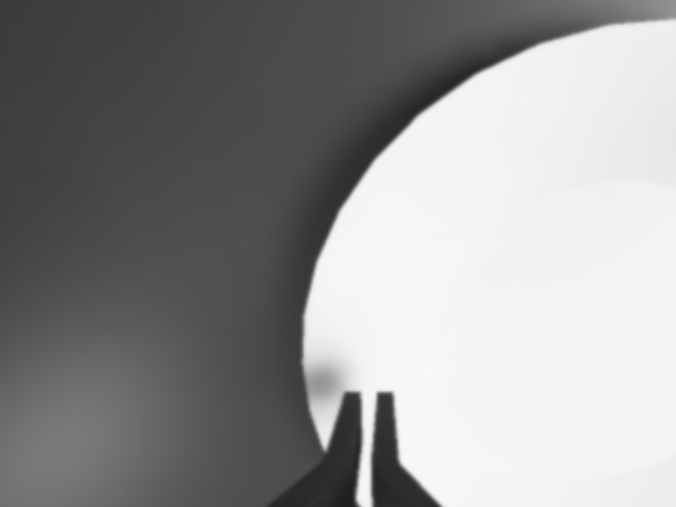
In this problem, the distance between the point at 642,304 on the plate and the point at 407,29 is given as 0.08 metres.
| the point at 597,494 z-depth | 0.14 metres |
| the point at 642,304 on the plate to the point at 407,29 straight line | 0.08 metres |
